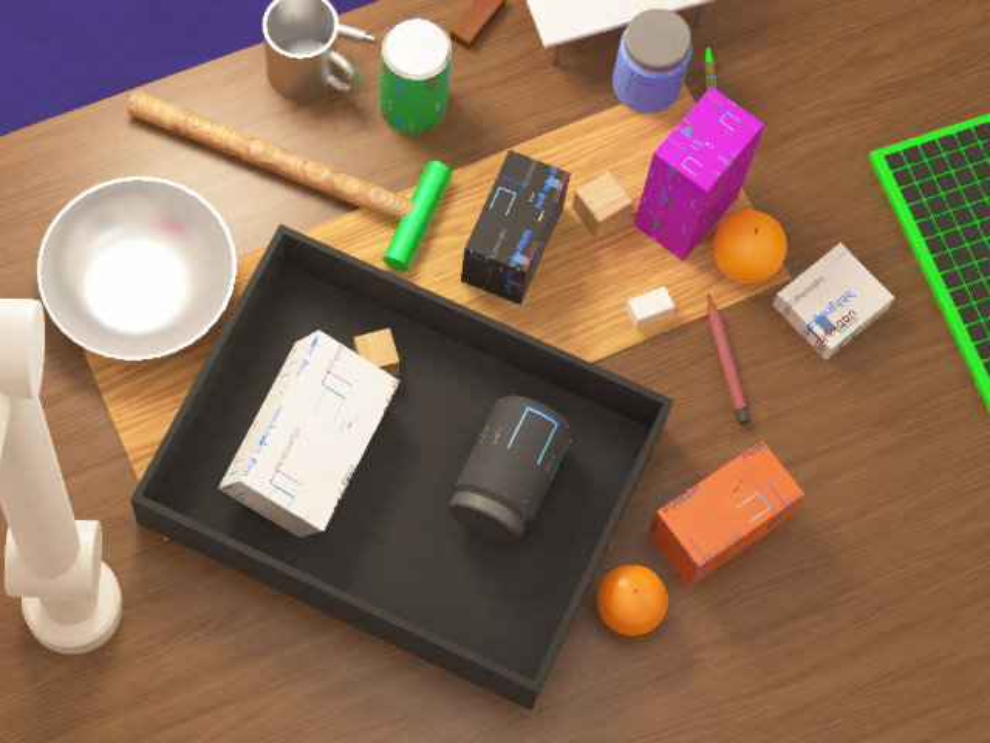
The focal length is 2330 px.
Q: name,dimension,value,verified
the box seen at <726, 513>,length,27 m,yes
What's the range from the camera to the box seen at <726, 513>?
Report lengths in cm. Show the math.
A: 27 m can't be right, so I'll go by the picture.
Actual span ≈ 13.4 cm
Endpoints: (664, 554), (787, 470)
Span in the image = √((787 - 664)² + (554 - 470)²) = 149 px
Depth = focal length · actual span / span in the image = 2330 · 13.4 / 149 = 209.5 cm
